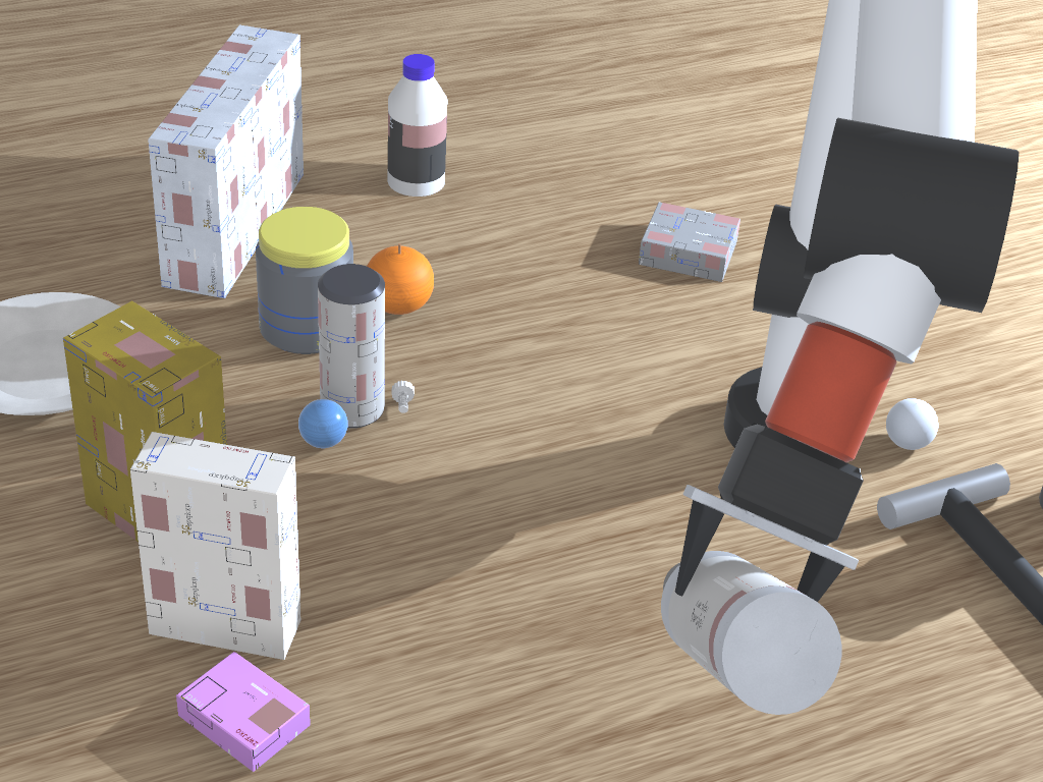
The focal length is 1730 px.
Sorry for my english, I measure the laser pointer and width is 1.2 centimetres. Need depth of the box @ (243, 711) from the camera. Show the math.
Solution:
Actual span ≈ 7.7 cm
Edge pixels: (200, 677), (287, 742)
Span in the image = √((287 − 200)² + (742 − 677)²) = 109 px
Distance = focal length × actual span ÷ span in the image = 1730 × 7.7 ÷ 109 = 122.2 cm
